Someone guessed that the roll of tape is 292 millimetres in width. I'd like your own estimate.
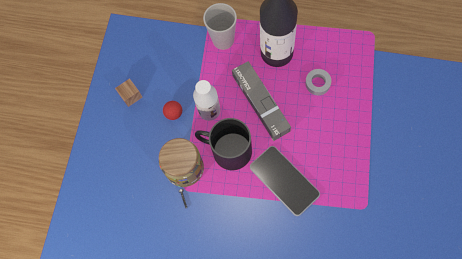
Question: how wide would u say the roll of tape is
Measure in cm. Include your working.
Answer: Depth ≈ 123.9 cm
Endpoints: (305, 82), (331, 82)
Span in the image = 331 - 305 = 26 px
Focal length ≈ 560 px
True span = depth · span in the image / focal length = 123.9 · 26 / 560 = 5.8 cm
